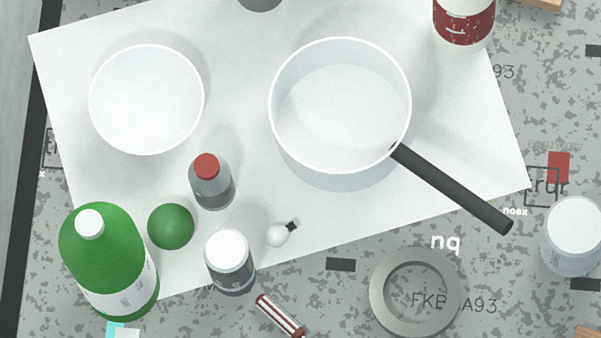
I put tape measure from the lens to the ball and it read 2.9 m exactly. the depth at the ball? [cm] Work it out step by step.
Depth = 290.0 cm (your figure)
No estimate is needed, so the answer is 290.0 cm.
